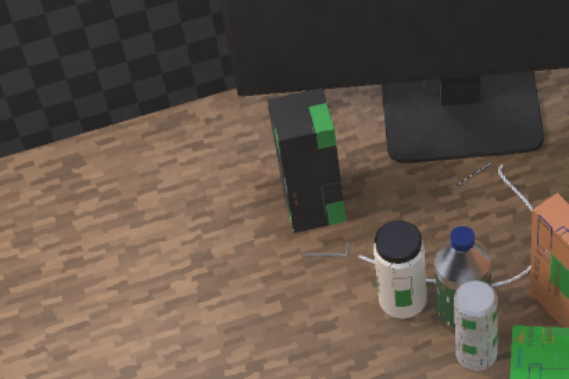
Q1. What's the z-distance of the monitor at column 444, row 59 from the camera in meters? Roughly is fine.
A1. 2.2 meters.

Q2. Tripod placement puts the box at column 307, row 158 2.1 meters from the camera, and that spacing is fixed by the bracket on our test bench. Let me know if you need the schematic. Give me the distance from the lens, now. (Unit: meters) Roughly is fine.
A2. 2.1 meters.

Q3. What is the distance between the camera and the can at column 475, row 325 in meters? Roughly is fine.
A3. 2 meters.

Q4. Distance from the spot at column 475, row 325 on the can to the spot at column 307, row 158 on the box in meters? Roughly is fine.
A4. 0.3 meters.

